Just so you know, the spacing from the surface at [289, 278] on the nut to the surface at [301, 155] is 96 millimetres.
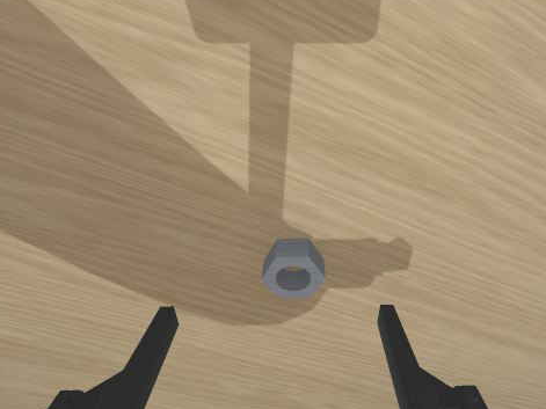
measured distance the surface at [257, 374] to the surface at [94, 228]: 210 millimetres
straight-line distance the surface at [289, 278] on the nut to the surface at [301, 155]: 96 millimetres
